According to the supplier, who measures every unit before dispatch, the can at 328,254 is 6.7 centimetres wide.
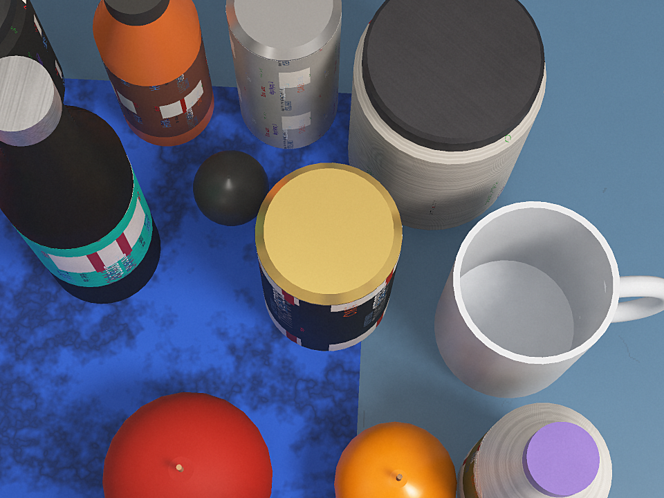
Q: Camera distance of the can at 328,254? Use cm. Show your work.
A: Actual size ≈ 6.7 cm (your figure)
Endpoints: (257, 256), (398, 256)
Size in the image = 398 − 257 = 141 px
Focal length ≈ 1400 px
Distance from the camera = focal length × actual size / size in the image = 1400 × 6.7 / 141 = 66.5 cm
